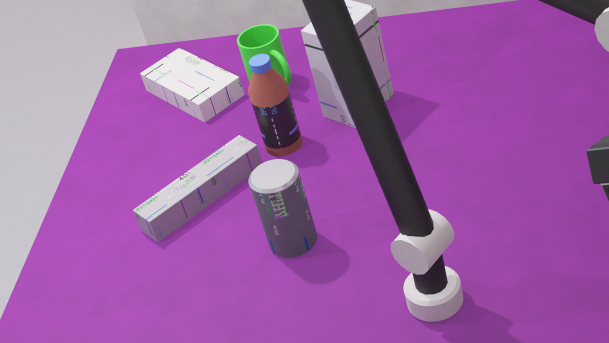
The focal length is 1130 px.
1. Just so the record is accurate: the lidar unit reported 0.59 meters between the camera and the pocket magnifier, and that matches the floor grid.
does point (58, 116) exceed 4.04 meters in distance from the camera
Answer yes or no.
No.
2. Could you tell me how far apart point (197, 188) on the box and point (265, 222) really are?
0.17 meters.
